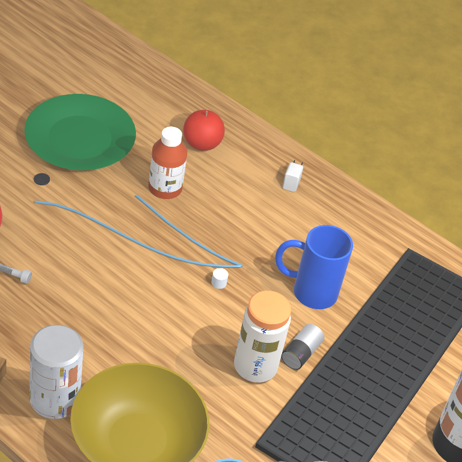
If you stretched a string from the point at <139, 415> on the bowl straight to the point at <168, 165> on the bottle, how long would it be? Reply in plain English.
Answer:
Looks like 0.41 meters.
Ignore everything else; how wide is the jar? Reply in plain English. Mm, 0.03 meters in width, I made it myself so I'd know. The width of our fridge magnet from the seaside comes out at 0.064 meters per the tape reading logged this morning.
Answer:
From what you told me, 0.03 meters.
